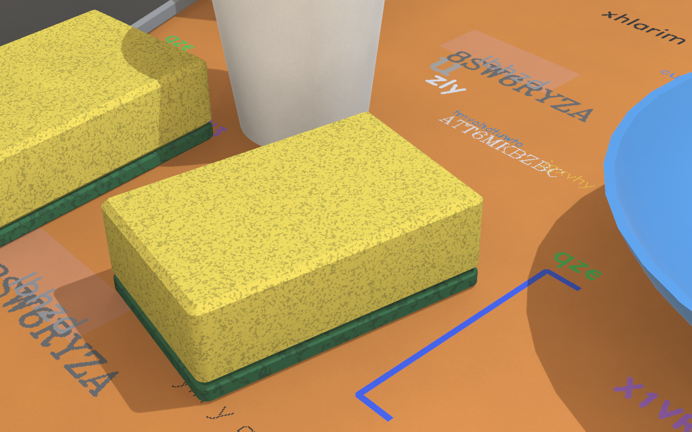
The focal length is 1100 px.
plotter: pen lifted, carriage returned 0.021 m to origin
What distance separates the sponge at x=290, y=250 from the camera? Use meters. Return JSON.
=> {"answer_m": 0.293}
